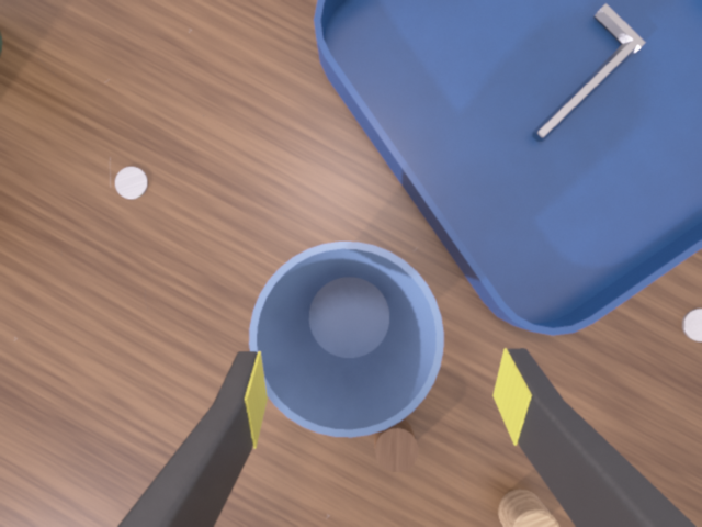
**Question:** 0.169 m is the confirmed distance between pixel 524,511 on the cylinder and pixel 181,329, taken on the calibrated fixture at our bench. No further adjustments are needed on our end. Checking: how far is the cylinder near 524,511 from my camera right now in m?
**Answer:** 0.161 m

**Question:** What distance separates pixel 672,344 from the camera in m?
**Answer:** 0.178 m

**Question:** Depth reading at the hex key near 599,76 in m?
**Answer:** 0.174 m

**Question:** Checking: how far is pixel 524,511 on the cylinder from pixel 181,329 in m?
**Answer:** 0.169 m

